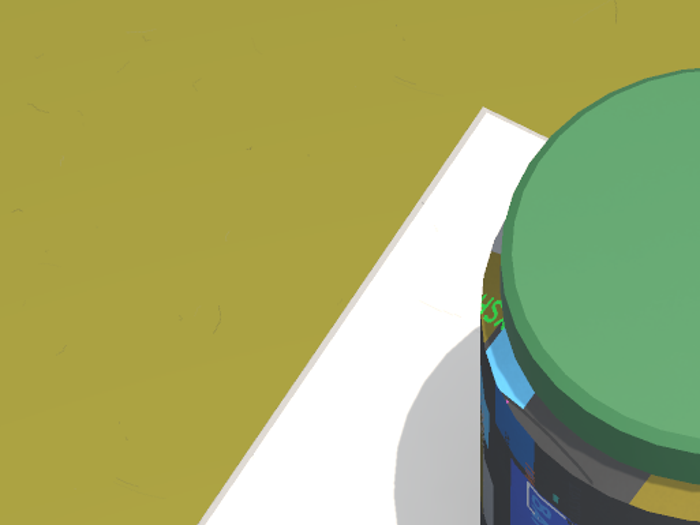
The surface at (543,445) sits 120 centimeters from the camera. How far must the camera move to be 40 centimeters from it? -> It works out to 80 centimeters.
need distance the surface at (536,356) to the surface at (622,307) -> Straight line: 1.8 centimeters.
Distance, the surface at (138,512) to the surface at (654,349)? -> 96.1 centimeters
